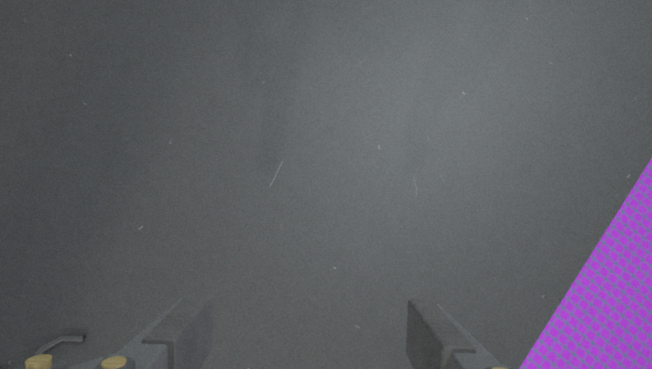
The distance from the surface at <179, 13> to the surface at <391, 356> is 21.9 centimetres.
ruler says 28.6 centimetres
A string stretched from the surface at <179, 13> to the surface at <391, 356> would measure 28.6 centimetres.
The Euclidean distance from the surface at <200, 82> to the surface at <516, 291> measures 26.3 centimetres.
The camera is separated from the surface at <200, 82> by 28.6 centimetres.
